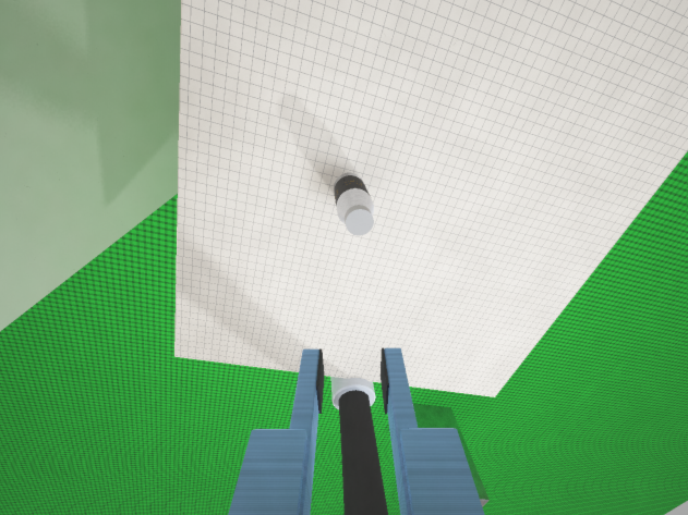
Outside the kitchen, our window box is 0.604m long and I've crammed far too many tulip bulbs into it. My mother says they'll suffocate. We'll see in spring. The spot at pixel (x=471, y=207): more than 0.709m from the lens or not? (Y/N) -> N.
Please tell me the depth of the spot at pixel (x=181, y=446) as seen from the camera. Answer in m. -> 2.058m.
